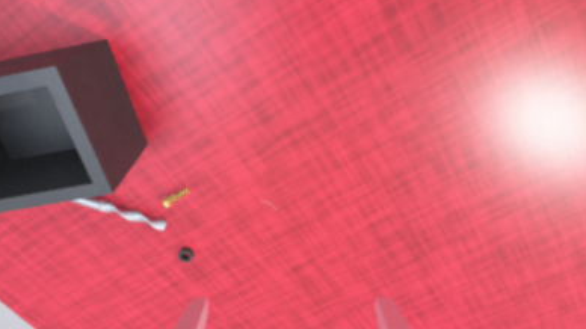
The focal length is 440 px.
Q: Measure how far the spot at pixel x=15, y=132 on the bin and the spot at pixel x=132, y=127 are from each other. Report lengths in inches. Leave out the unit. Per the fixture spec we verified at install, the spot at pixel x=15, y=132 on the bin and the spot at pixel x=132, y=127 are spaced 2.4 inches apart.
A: 2.4
